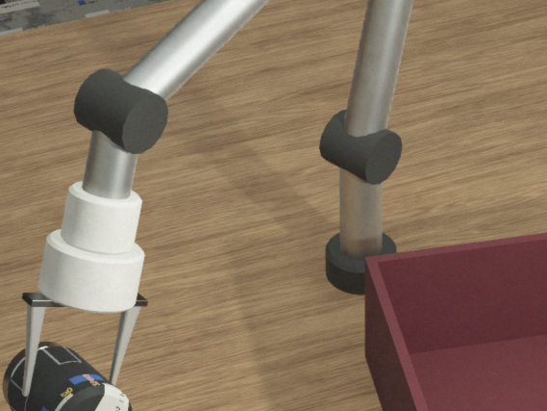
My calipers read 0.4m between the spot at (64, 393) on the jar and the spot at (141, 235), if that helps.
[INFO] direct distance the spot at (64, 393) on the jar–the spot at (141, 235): 0.4m
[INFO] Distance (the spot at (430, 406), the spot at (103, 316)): 0.3m
